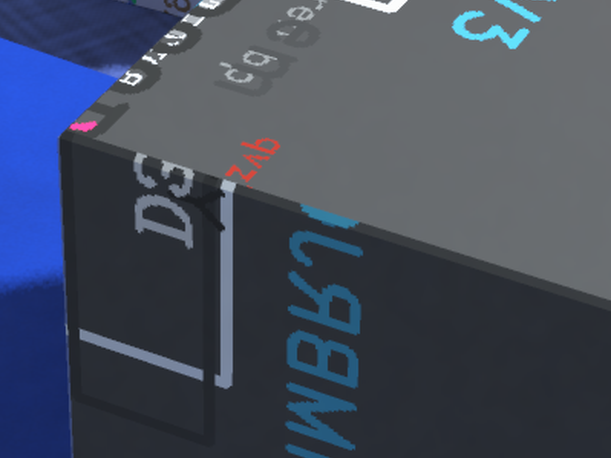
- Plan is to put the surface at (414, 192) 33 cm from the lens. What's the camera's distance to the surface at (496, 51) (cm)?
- ~34 cm
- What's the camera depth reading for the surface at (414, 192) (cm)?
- ~32 cm
